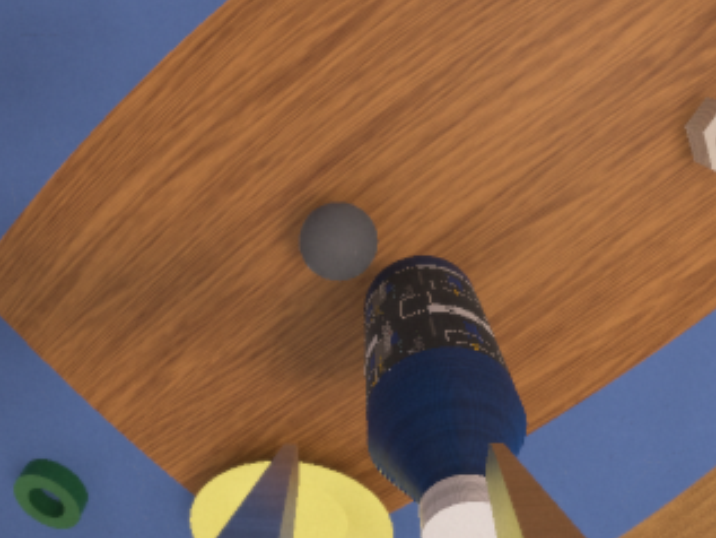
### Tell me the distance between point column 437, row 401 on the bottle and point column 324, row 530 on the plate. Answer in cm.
about 24.5 cm

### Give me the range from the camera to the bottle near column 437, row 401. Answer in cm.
about 20.1 cm

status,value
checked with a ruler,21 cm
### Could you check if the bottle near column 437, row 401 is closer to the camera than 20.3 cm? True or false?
false

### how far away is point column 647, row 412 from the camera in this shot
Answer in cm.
about 37.7 cm

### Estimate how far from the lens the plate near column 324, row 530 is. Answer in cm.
about 41 cm

